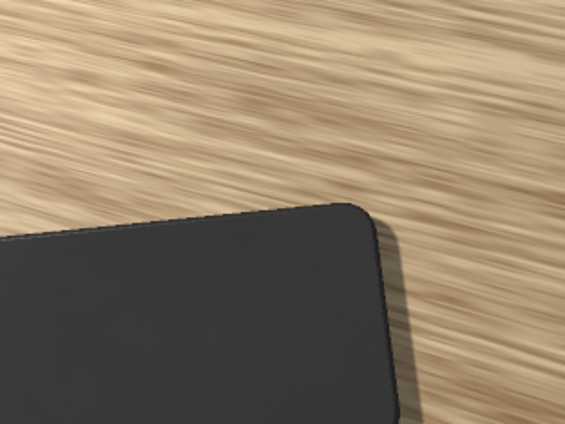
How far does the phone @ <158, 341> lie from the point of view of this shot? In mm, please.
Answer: Roughly 222 millimeters.
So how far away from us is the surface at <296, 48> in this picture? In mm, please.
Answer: Roughly 253 millimeters.
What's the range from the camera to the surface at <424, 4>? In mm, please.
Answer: Roughly 254 millimeters.
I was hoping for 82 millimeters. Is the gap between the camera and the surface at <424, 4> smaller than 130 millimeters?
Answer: Nope.
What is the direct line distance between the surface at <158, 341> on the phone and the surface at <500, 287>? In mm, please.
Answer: Roughly 108 millimeters.
